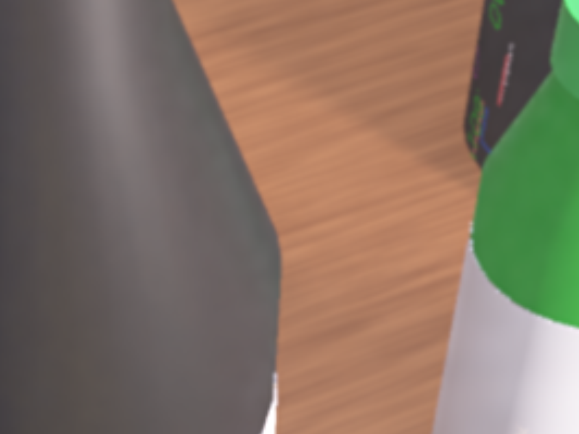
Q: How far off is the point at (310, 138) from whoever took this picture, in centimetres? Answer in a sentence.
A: The point at (310, 138) is at a depth of 42.7 cm.
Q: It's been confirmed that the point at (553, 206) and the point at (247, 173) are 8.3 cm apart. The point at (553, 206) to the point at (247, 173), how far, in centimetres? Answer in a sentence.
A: The segment joining the point at (553, 206) and the point at (247, 173) has a length of 8.3 cm.
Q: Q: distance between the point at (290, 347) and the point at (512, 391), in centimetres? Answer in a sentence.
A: In the real scene, the point at (290, 347) and the point at (512, 391) are separated by 9.1 cm, point to point.
